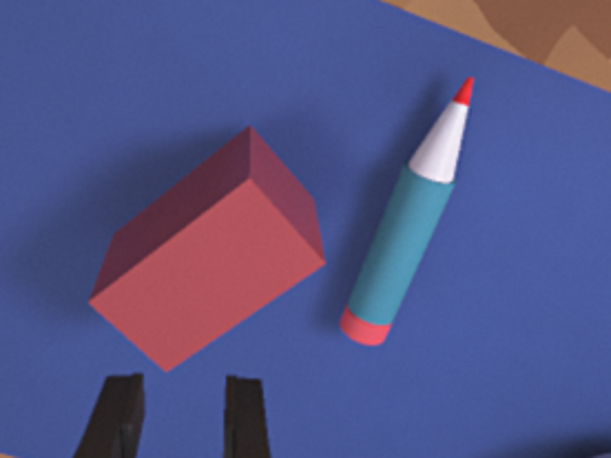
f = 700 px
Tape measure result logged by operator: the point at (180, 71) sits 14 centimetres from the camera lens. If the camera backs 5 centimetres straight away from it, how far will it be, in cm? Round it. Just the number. 19
